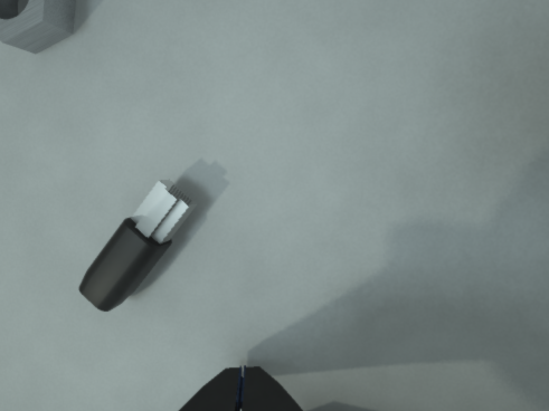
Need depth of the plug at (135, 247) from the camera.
Along the camera's viewing axis, the plug at (135, 247) is 4.8 in out.
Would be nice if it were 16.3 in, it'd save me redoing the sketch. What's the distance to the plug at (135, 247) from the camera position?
In camera coordinates, the plug at (135, 247) has a depth of 4.8 in.
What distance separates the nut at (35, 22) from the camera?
The distance between the lens and the nut at (35, 22) is 4.8 in.
